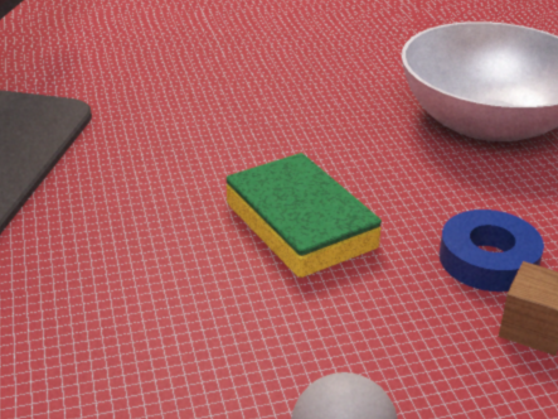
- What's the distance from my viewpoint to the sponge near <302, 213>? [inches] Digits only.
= 24
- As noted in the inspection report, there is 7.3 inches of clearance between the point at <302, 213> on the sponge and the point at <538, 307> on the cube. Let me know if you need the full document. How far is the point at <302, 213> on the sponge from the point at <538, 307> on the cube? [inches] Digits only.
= 7.3
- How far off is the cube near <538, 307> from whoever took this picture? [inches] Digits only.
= 21.3
